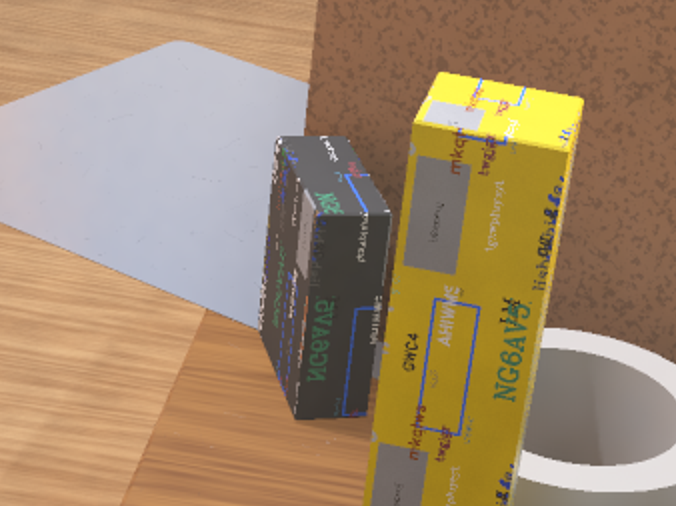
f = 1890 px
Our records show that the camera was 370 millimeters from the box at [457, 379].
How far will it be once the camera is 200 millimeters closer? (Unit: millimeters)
170 millimeters.
